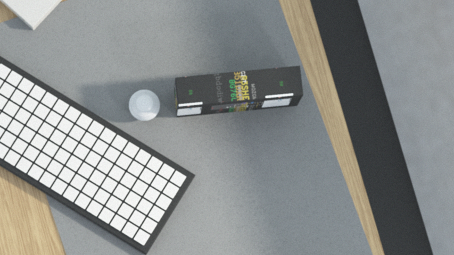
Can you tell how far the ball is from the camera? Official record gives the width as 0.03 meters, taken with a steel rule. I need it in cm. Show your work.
Actual span ≈ 3.0 cm (from the question)
Edges: (129, 105), (159, 105)
Apparent span = 159 - 129 = 30 px
Focal length ≈ 1650 px
Distance from the camera = focal length * actual span / apparent span = 1650 * 3.0 / 30 = 165.0 cm
